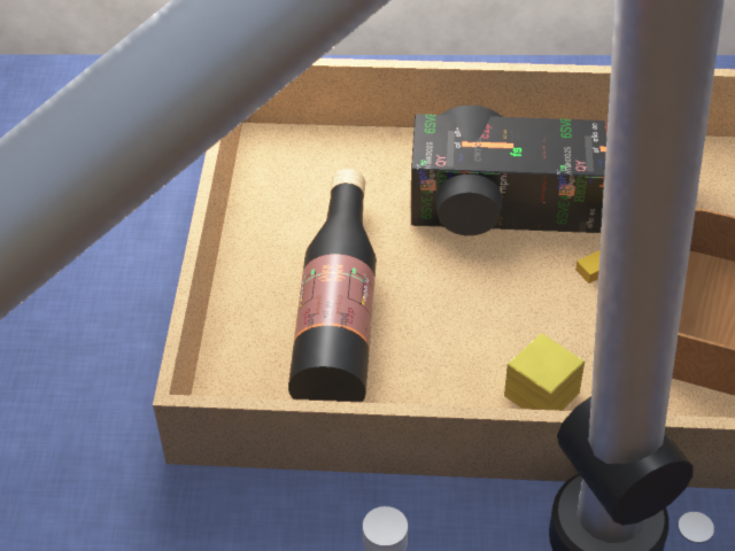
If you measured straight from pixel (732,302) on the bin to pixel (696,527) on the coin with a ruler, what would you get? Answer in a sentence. The direct distance between pixel (732,302) on the bin and pixel (696,527) on the coin works out to 222 mm.
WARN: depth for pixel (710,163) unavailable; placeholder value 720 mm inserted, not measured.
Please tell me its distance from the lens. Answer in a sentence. The depth of pixel (710,163) is 1225 mm.
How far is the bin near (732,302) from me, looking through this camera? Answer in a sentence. Seen from the camera, the bin near (732,302) lies at a depth of 1107 mm.
